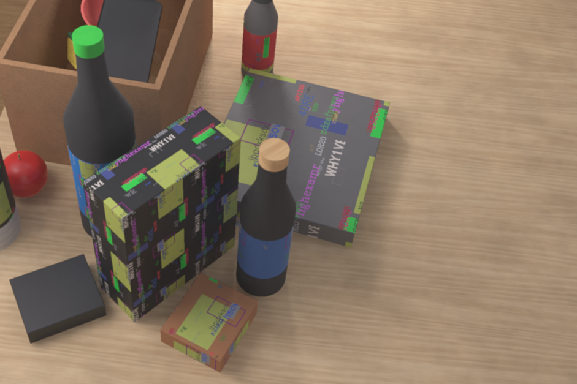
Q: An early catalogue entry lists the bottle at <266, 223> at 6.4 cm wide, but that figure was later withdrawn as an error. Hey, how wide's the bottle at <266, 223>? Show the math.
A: Distance: about 86.7 cm
Edge pixels: (240, 213), (294, 221)
Size in pixels = sqrt((294 - 240)^2 + (221 - 213)^2) = 55 px
Focal length: about 820 px
Actual size = distance * size in pixels / focal length = 86.7 * 55 / 820 = 5.8 cm
